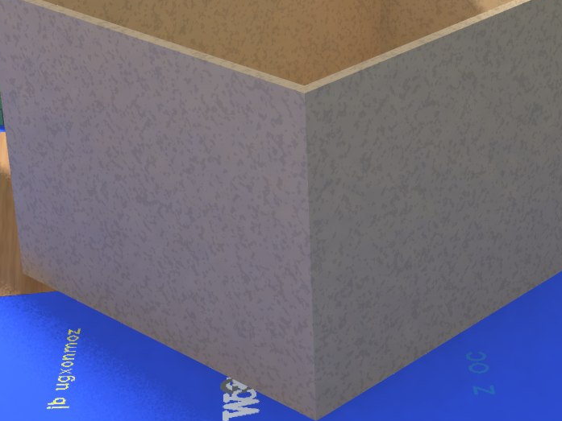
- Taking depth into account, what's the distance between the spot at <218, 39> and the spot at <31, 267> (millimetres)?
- 234 mm
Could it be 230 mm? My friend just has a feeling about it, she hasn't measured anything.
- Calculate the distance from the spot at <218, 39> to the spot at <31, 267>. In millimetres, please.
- 234 mm
